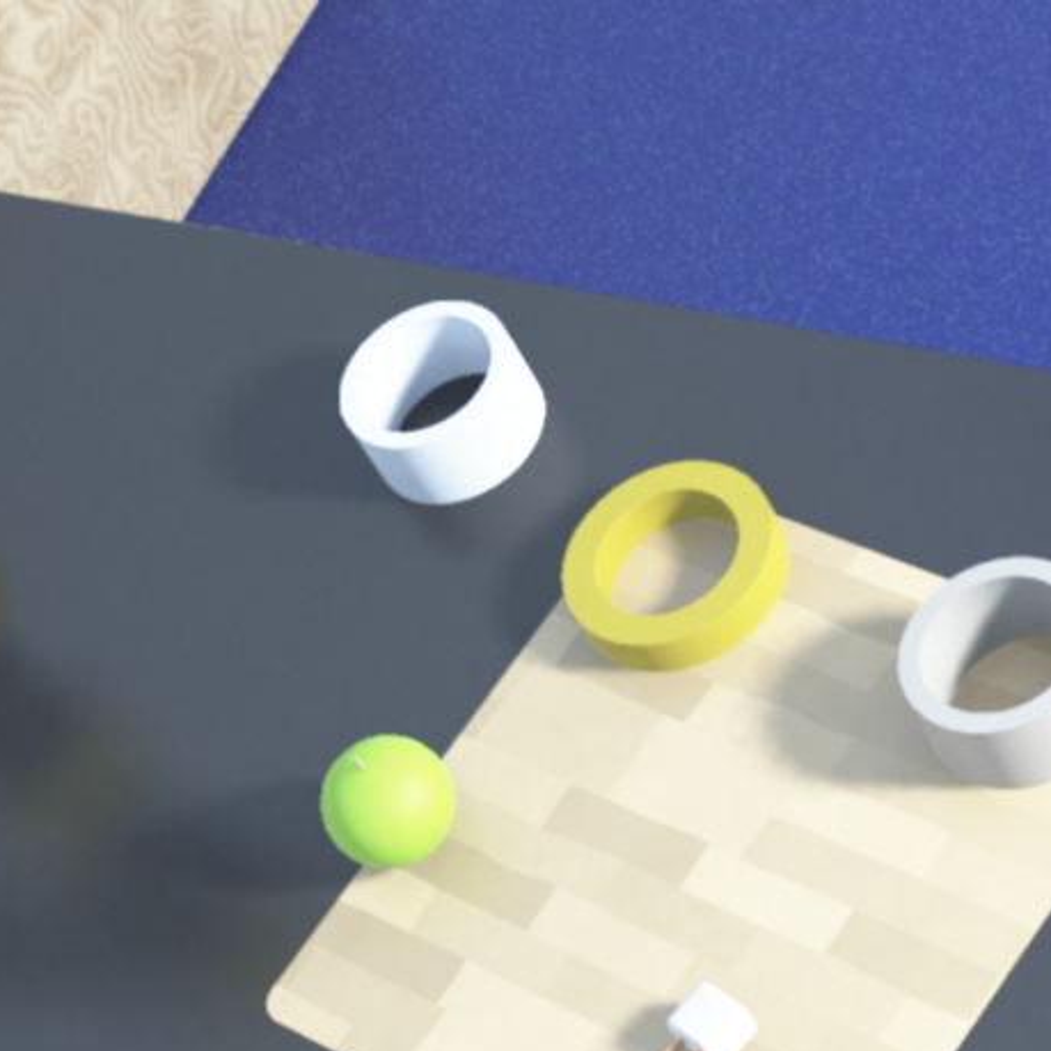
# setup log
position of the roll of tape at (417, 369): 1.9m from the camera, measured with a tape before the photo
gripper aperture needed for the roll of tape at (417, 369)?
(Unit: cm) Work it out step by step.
Distance ≈ 190.0 cm, as given
Endpoints: (367, 453), (518, 353)
Apparent size = √((518 − 367)² + (453 − 353)²) = 181 px
Focal length ≈ 3920 px
True size = distance × apparent size / focal length = 190.0 × 181 / 3920 = 8.8 cm
